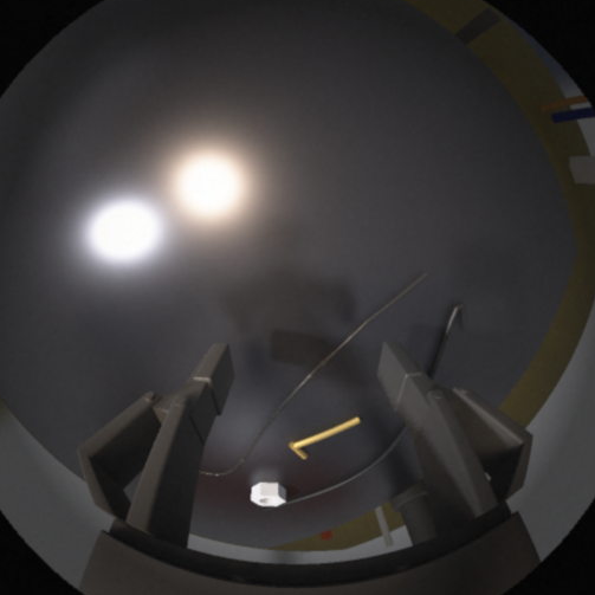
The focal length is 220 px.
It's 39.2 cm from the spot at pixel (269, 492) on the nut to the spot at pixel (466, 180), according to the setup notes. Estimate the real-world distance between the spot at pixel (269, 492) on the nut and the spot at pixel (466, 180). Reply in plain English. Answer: Based on your figure, 39.2 cm.
